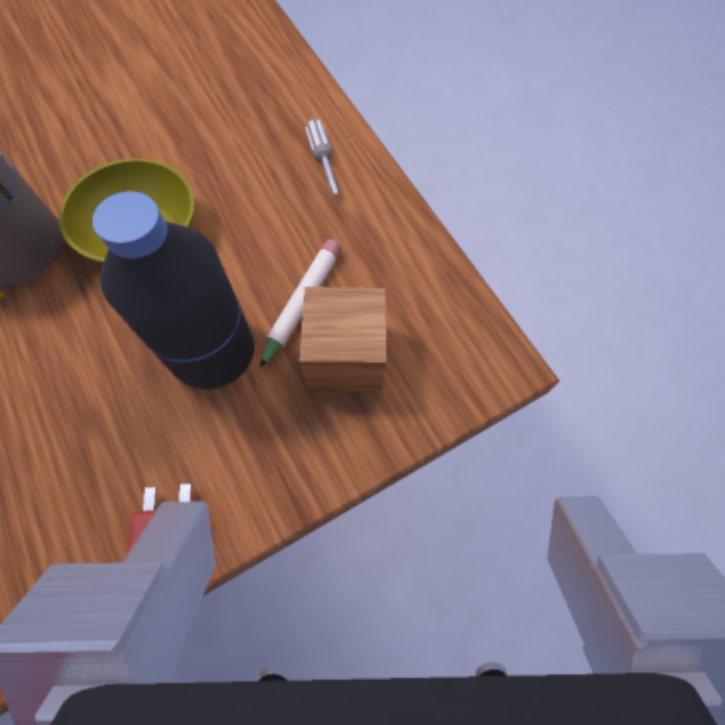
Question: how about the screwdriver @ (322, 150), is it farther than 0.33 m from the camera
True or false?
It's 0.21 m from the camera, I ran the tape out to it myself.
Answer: false

